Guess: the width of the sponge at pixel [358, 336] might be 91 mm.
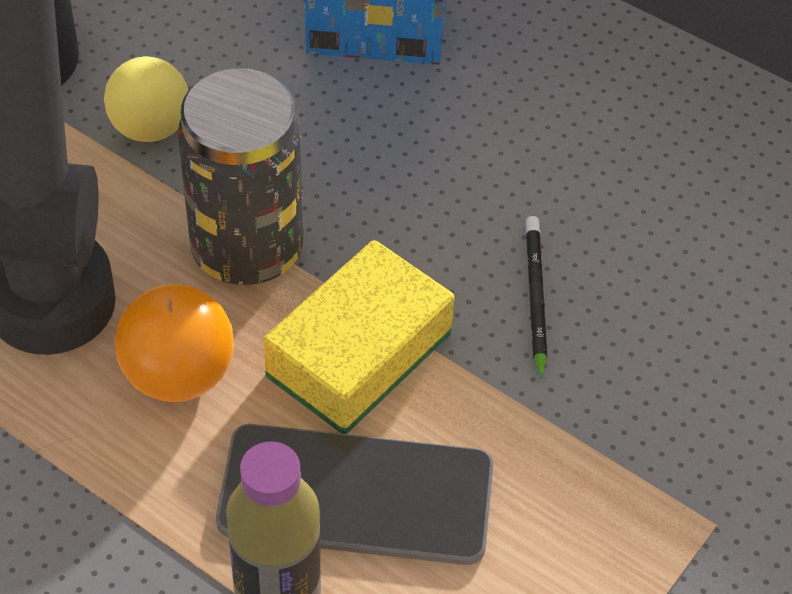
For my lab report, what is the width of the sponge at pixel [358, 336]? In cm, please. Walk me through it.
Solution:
Distance from the camera ≈ 108.2 cm
Edges: (317, 290), (402, 380)
Apparent size = √((402 − 317)² + (380 − 290)²) = 124 px
Focal length ≈ 1780 px
Physical size = distance from the camera × apparent size / focal length = 108.2 × 124 / 1780 = 7.5 cm
